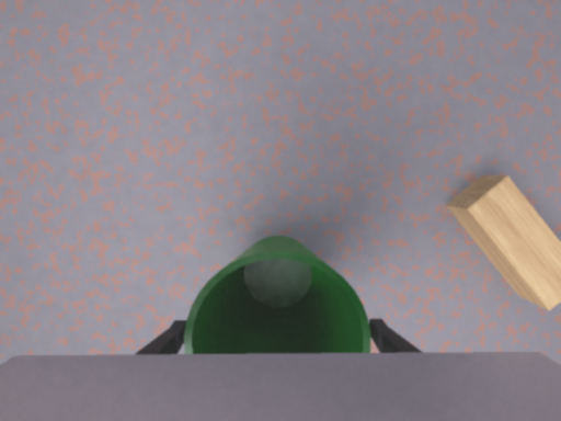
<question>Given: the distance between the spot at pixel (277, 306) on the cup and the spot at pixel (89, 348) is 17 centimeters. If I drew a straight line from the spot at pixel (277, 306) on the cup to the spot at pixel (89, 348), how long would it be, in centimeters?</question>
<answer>17 cm.</answer>
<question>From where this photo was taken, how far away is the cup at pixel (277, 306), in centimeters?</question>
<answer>31.9 cm.</answer>
